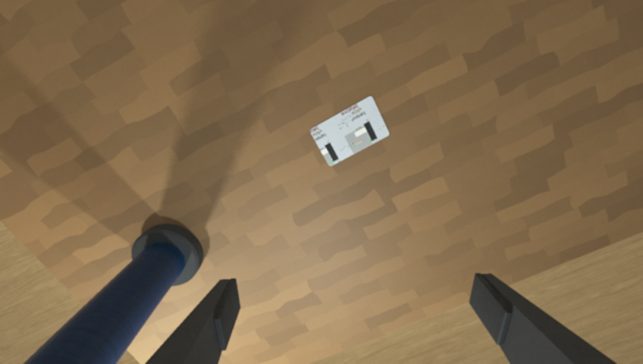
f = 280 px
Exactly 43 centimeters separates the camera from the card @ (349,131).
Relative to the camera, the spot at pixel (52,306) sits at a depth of 150 centimeters.
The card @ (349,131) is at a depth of 43 centimeters.
